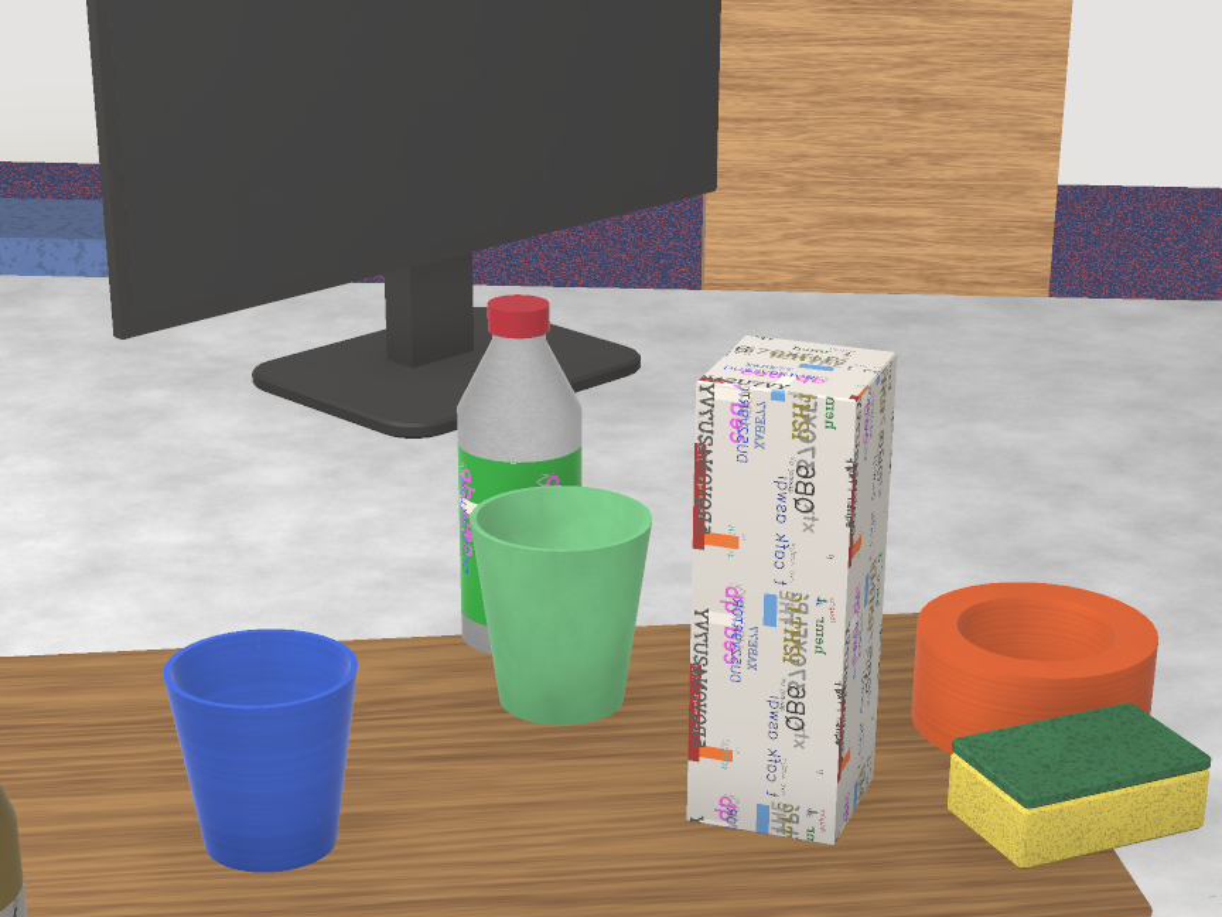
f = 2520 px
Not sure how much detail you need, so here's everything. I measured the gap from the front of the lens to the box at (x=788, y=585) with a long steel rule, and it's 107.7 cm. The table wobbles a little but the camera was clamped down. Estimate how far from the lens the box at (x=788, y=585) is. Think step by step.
Distance ≈ 107.7 cm, as given
So the depth is 107.7 cm.
